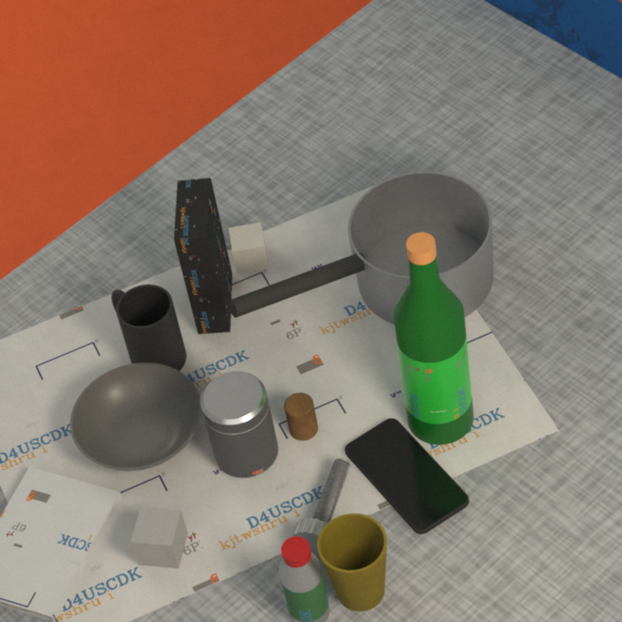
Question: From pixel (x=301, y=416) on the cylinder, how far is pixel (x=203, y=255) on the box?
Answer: Approximately 0.22 m.

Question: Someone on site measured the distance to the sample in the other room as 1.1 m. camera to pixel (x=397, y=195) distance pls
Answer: Approximately 2.42 m.

